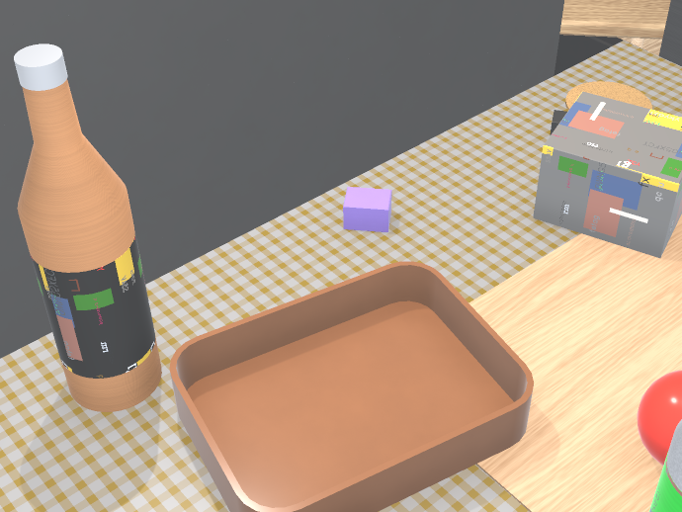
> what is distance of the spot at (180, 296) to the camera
The camera is 35.3 inches from the spot at (180, 296).
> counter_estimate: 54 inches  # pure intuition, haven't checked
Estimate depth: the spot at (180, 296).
35.3 inches, roughly.
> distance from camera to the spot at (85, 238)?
I'd say 26.7 inches.
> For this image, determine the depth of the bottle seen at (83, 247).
26.9 inches, roughly.
